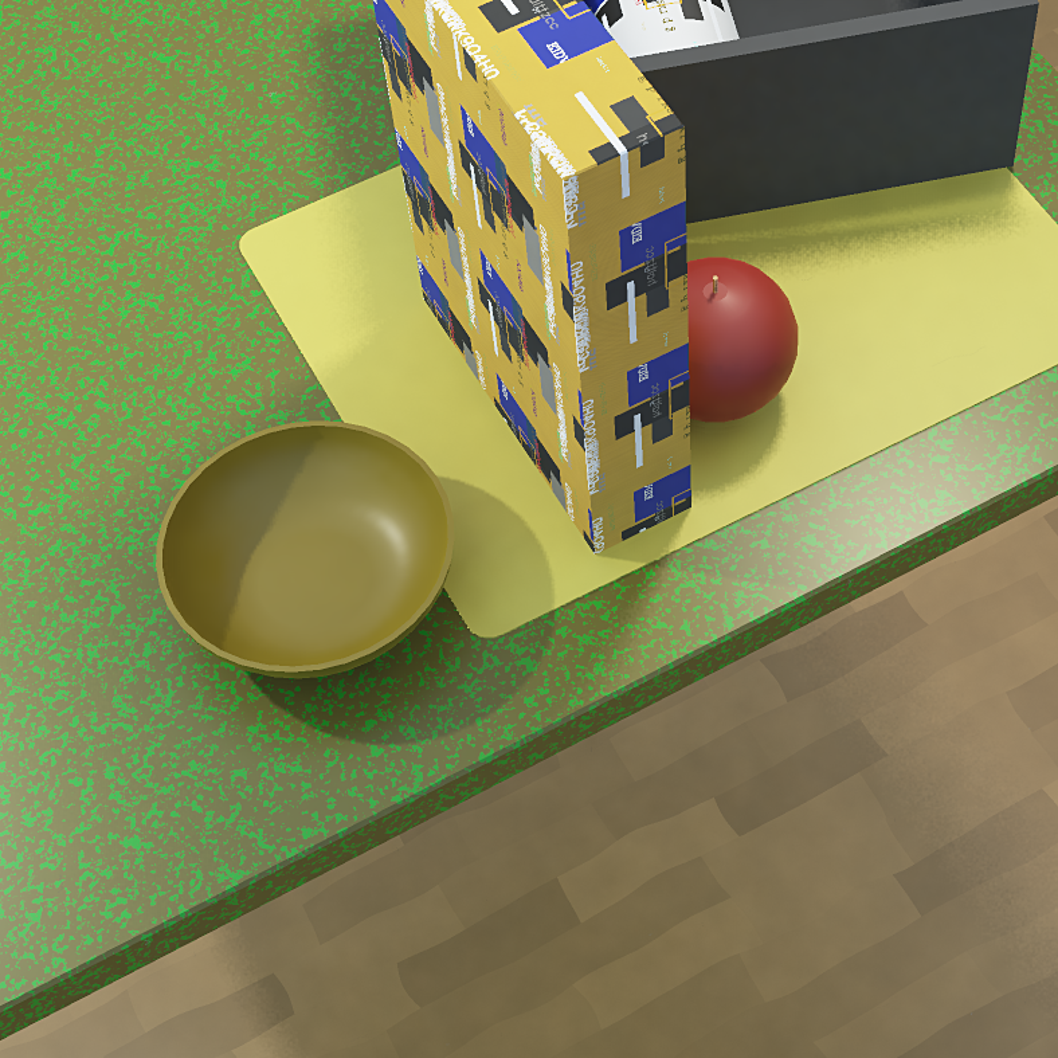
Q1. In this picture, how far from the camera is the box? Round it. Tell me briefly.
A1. Close to 94 cm.

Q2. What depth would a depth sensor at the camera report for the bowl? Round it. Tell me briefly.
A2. Close to 113 cm.

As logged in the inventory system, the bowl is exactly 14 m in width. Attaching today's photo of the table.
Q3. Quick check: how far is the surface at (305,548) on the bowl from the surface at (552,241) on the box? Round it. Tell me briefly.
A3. ~26 cm

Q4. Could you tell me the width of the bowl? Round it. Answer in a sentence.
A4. Roughly 14 cm. The 14 m figure must have the wrong number or unit.

